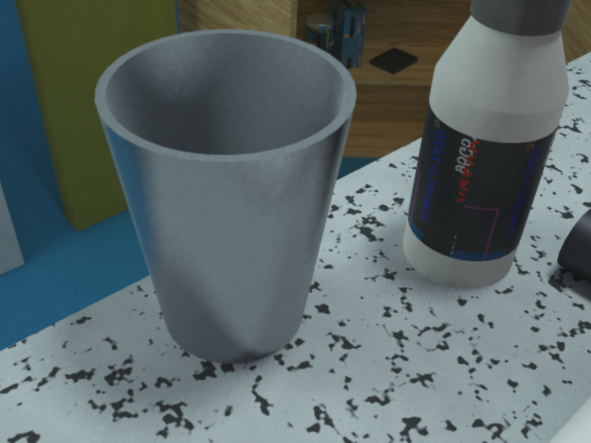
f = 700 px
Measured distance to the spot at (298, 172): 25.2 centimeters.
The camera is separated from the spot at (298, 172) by 25.2 centimeters.
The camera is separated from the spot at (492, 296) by 37.2 centimeters.
